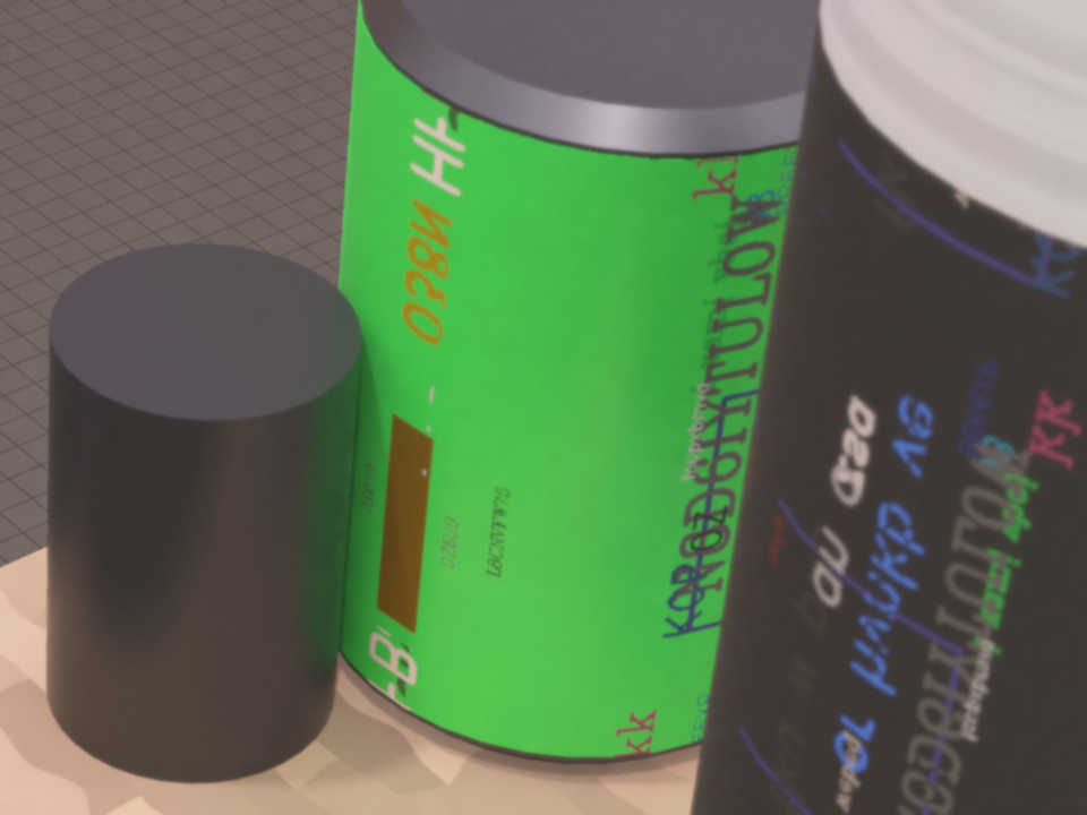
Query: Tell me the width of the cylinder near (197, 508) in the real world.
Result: Around 4.2 cm.
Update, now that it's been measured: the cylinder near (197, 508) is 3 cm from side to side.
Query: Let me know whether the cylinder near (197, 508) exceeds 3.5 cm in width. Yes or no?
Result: No.
